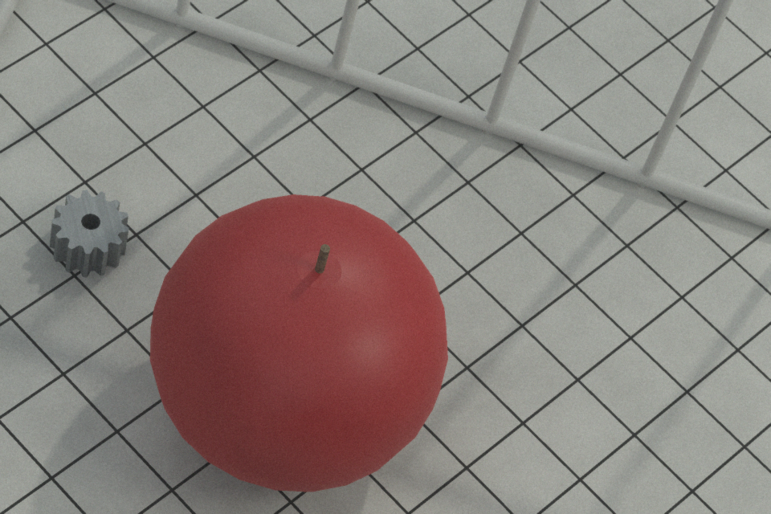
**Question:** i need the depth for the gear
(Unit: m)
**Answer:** 0.696

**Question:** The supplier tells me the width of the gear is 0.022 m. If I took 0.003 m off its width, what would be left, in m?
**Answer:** 0.019

